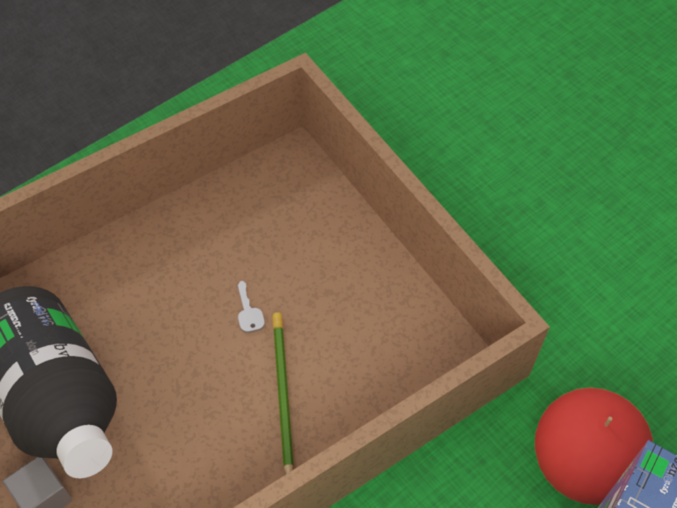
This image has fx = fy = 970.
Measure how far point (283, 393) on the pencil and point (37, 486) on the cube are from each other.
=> 17.5 cm.
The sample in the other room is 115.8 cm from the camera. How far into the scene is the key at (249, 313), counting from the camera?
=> 72.7 cm.
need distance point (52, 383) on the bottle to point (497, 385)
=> 29.9 cm.
